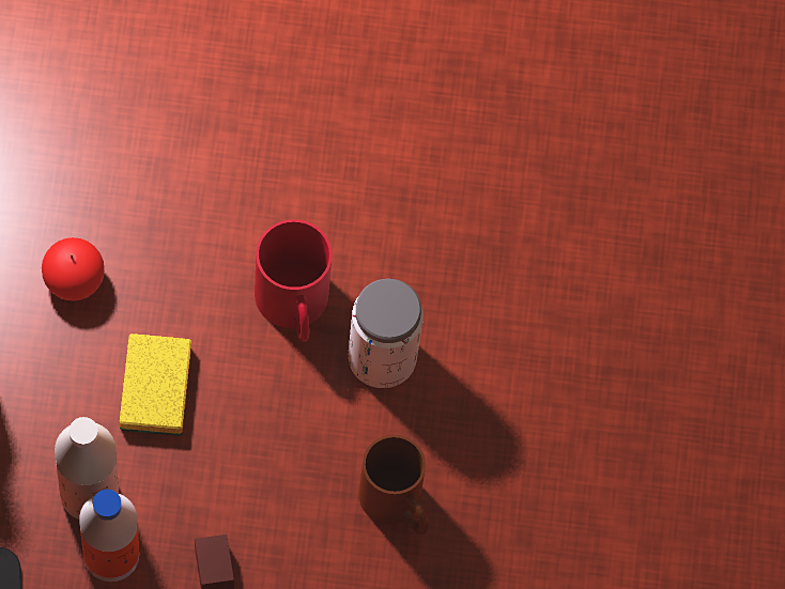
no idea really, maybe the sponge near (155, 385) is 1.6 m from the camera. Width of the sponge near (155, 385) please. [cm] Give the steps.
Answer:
Depth ≈ 388.0 cm
Edges: (124, 381), (186, 388)
Size in pixels = √((186 − 124)² + (388 − 381)²) = 62 px
Focal length ≈ 3510 px
Actual size = depth × size in pixels ÷ focal length = 388.0 × 62 ÷ 3510 = 6.9 cm
